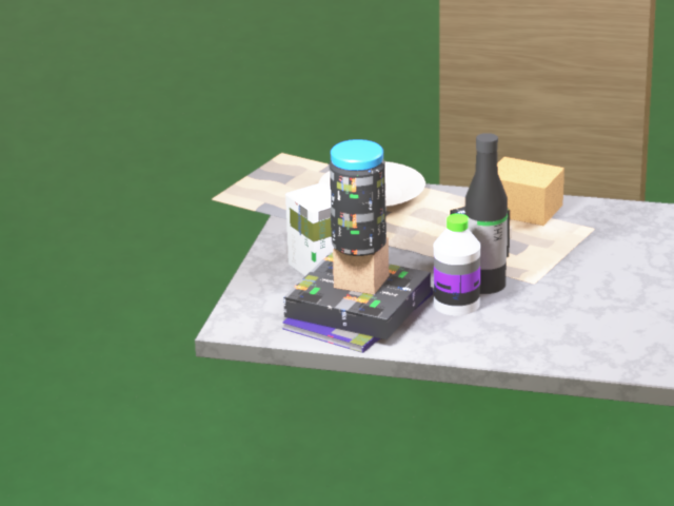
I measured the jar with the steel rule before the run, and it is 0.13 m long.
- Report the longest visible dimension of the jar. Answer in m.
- Based on your figure, 0.13 m.
